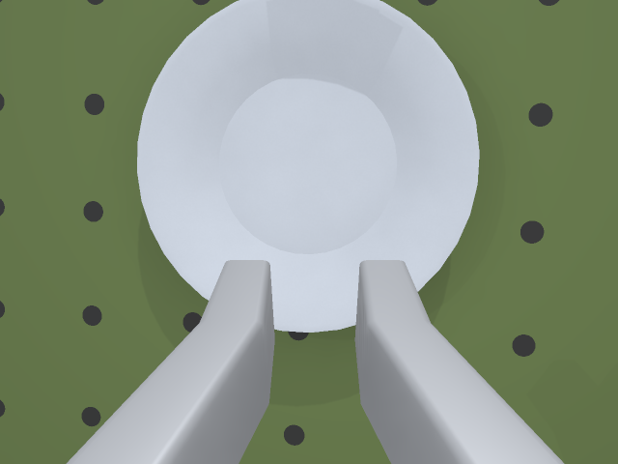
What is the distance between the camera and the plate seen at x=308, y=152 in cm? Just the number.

23.1

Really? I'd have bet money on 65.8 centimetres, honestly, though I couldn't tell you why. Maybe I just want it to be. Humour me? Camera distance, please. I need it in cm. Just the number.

23.1

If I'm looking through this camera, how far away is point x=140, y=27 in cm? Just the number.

24

